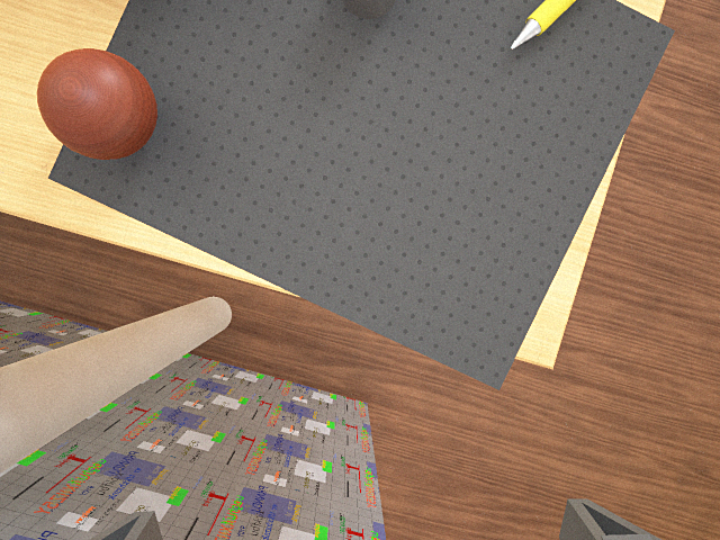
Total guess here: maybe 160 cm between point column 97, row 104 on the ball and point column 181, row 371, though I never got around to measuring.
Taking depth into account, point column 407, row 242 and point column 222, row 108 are 14 cm apart.
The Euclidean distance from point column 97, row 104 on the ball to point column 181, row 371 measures 88.5 cm.
